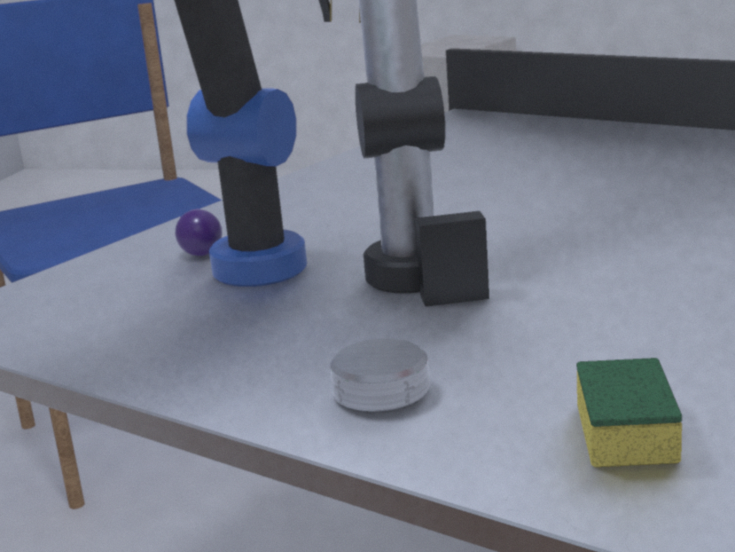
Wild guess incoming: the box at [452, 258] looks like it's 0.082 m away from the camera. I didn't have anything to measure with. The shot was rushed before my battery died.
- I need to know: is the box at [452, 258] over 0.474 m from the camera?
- yes
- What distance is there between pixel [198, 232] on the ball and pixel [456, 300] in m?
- Looks like 0.352 m.
